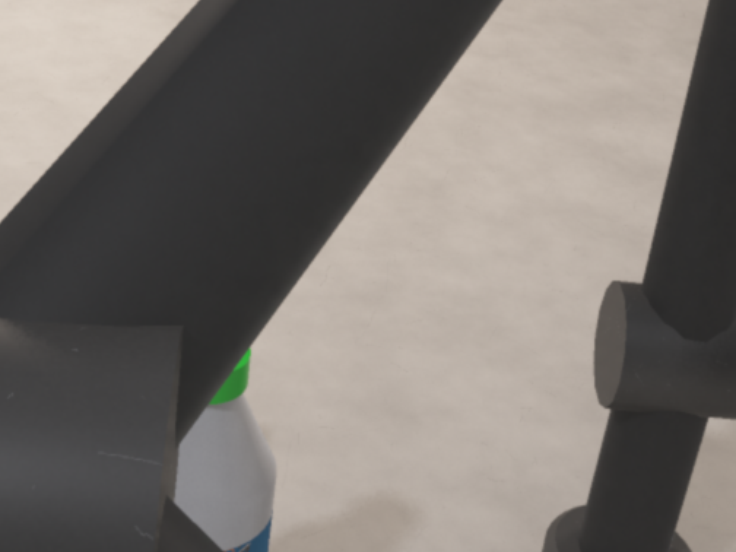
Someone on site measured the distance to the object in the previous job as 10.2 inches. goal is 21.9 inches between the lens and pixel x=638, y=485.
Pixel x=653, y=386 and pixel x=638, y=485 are 2.3 inches apart.
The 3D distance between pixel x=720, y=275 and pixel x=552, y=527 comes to 6.5 inches.
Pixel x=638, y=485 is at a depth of 24.8 inches.
